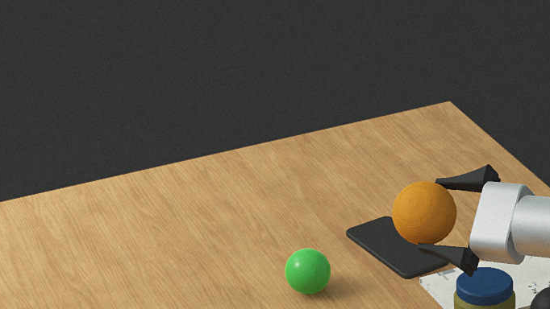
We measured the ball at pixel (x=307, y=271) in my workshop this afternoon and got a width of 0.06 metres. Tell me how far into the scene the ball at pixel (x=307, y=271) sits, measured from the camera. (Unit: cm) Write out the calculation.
Real size = 6.0 cm, as given
Edges: (285, 271), (330, 271)
Size in the image = 330 - 285 = 45 px
Focal length ≈ 1730 px
Depth = focal length * real size / size in the image = 1730 * 6.0 / 45 = 230.7 cm
